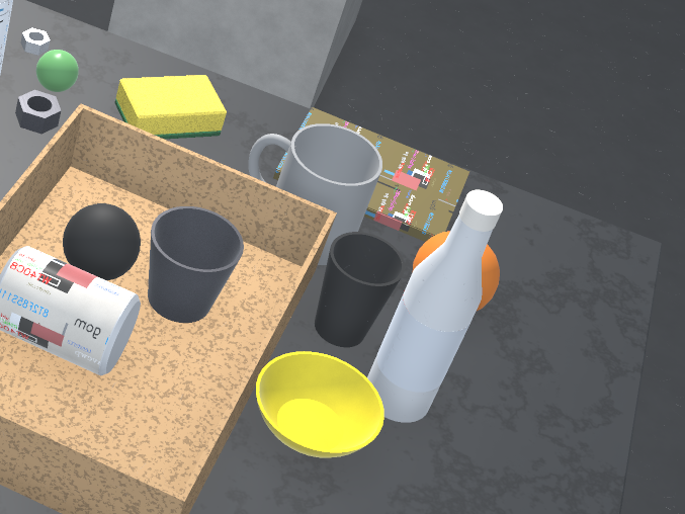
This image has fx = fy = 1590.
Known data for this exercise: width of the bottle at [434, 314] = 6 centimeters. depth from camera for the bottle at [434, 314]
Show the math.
Actual size = 6.0 cm (your figure)
Endpoints: (404, 290), (471, 320)
Size in the image = √((471 − 404)² + (320 − 290)²) = 73 px
Distance from the camera = focal length × actual size / size in the image = 1590 × 6.0 / 73 = 130.7 cm
